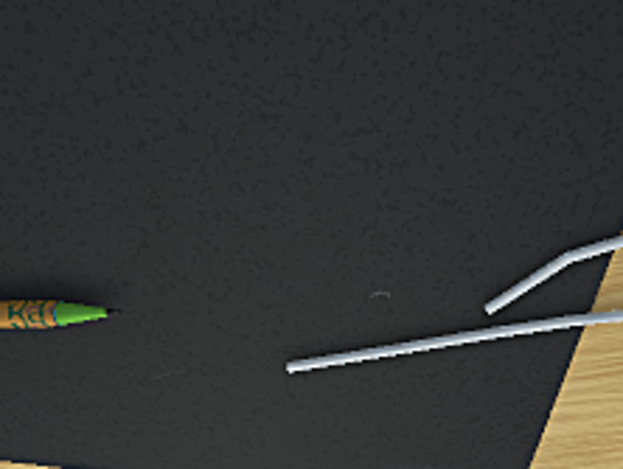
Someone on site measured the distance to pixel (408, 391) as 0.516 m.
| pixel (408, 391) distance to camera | 0.516 m |
